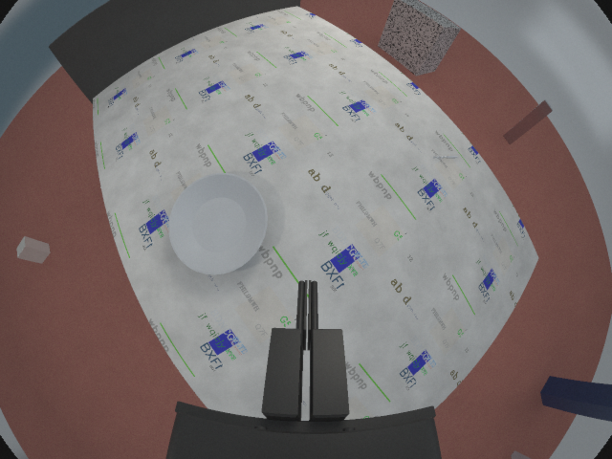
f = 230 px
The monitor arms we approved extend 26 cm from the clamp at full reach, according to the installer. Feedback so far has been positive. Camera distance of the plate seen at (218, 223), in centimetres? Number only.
33

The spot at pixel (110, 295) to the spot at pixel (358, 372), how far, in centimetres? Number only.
128.2

